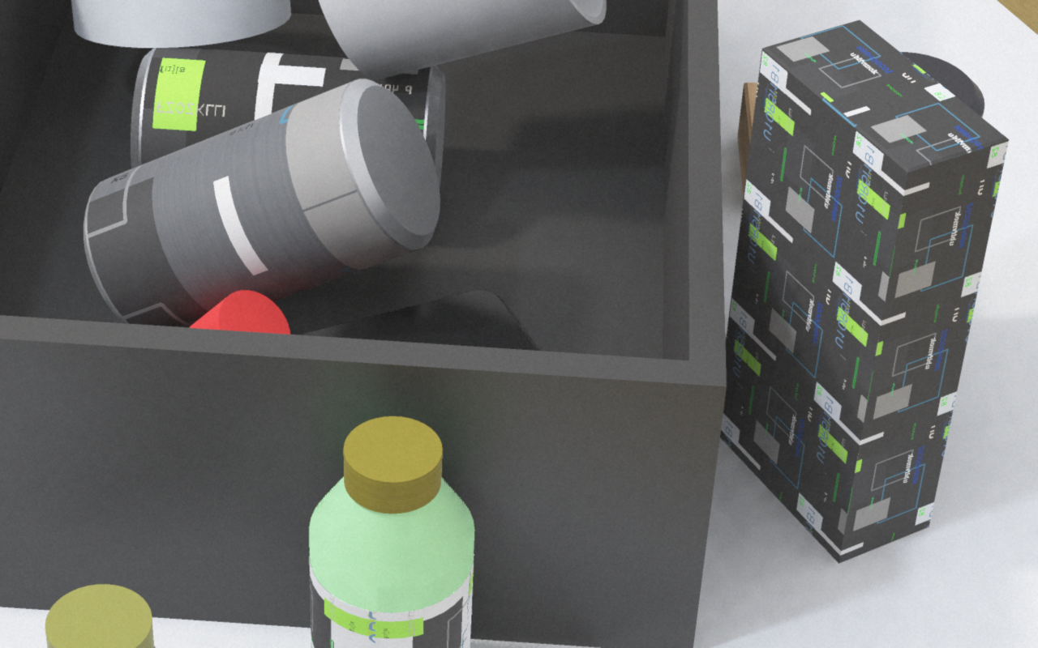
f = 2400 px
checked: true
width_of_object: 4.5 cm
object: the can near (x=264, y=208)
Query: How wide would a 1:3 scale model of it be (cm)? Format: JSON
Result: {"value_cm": 1.5}
